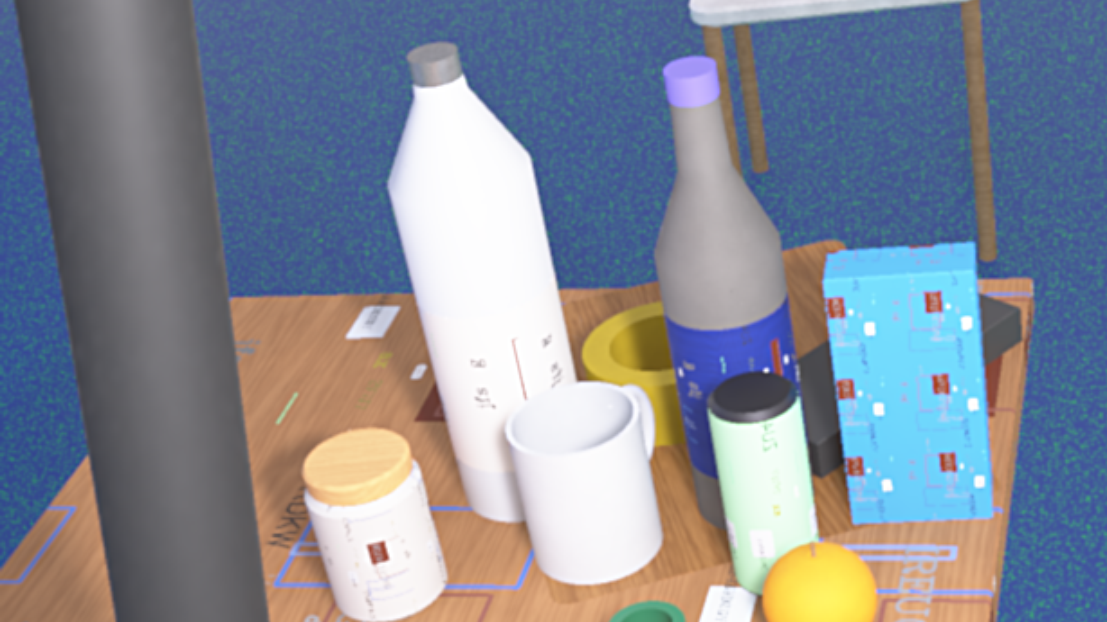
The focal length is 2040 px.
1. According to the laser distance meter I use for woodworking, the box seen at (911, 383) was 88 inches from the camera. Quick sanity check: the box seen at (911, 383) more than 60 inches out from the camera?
yes
